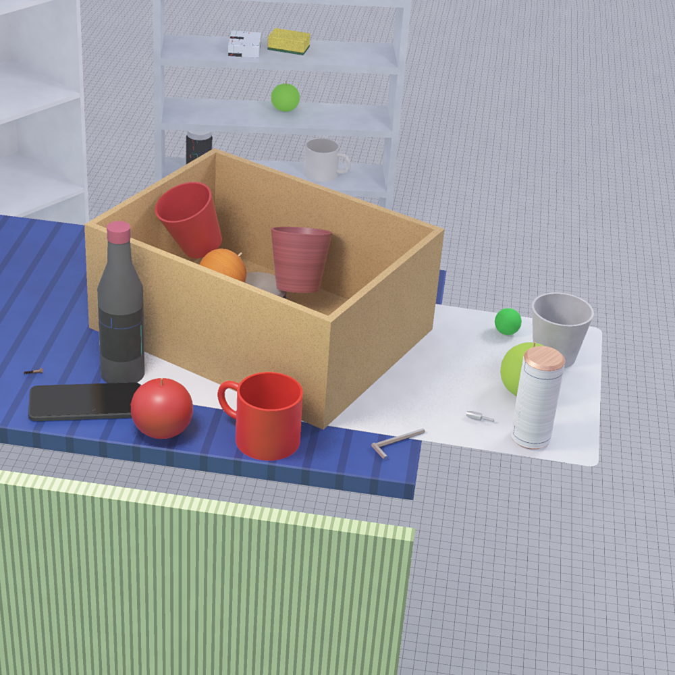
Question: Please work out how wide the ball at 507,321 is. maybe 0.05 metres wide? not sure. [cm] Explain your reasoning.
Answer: Depth ≈ 204.1 cm
Endpoints: (494, 321), (521, 321)
Size in the image = 521 - 494 = 27 px
Focal length ≈ 1400 px
Real size = depth × size in the image / focal length = 204.1 × 27 / 1400 = 3.9 cm
